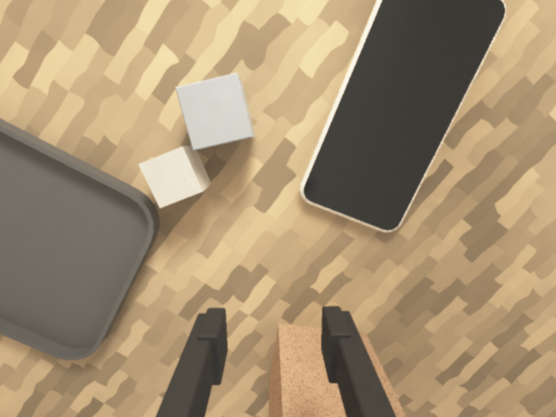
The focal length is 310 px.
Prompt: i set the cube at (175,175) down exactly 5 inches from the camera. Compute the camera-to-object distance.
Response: 5 inches

